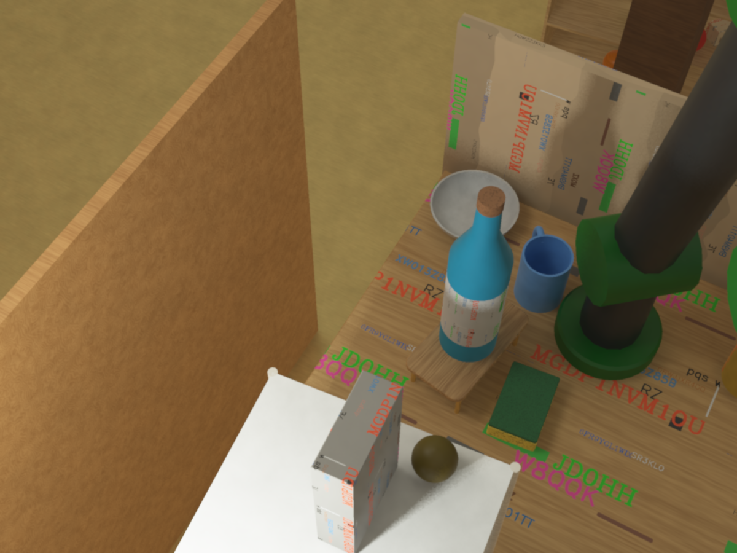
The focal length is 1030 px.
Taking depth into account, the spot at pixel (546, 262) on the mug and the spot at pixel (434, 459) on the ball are 56 centimetres apart.
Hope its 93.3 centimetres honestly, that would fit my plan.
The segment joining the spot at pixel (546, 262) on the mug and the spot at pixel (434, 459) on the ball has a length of 56 centimetres.
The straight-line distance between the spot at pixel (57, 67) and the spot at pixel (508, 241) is 164 centimetres.
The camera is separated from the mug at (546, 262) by 146.4 centimetres.
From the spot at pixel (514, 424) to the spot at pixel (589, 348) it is 15.5 centimetres.
